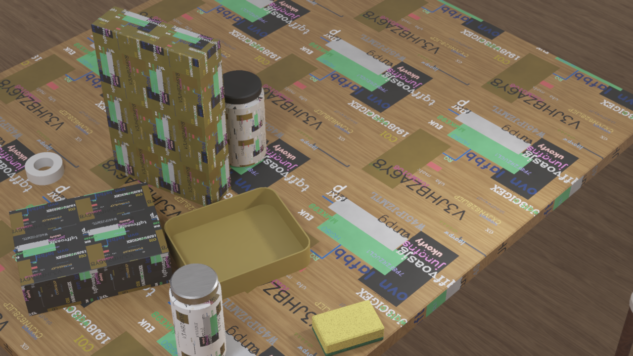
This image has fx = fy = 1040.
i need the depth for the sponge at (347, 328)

1.42 m

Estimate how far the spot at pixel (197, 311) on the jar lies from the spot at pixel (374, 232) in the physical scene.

0.38 m

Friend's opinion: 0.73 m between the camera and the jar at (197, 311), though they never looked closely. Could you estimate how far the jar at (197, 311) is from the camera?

1.32 m

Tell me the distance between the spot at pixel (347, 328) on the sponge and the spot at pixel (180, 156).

0.38 m

